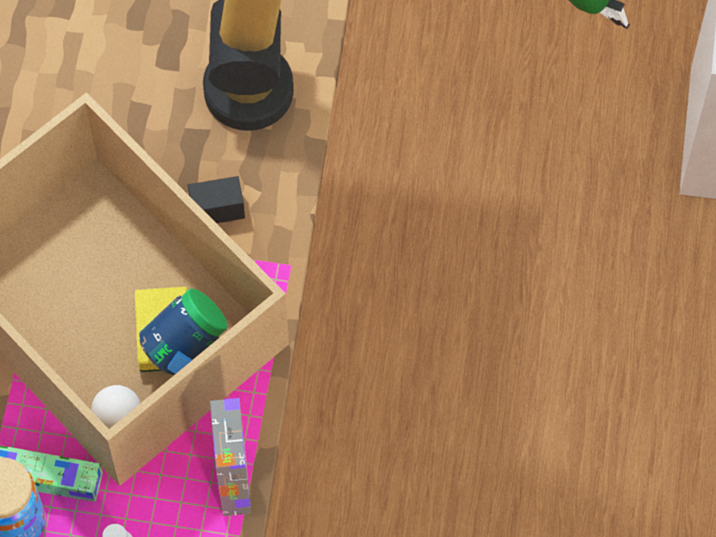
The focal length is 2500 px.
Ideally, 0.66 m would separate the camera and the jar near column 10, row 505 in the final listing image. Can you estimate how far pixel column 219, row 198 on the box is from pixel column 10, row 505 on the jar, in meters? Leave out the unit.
0.54

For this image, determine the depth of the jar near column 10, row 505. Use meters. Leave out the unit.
3.15

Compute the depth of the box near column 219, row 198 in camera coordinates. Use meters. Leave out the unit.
3.42

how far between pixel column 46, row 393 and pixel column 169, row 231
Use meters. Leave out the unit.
0.31

